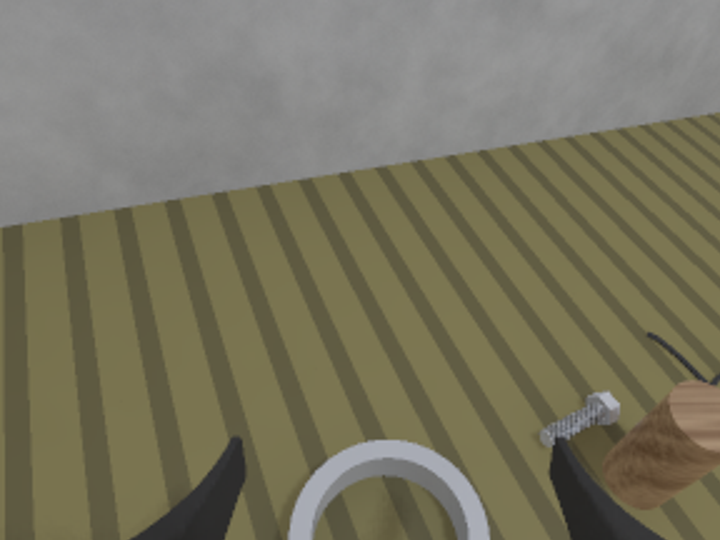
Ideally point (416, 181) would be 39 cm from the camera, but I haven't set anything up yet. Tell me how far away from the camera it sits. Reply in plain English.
Approximately 47.1 cm.
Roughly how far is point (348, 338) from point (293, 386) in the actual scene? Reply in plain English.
Around 5 cm, point to point.
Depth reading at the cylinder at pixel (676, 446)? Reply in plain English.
Around 22.7 cm.
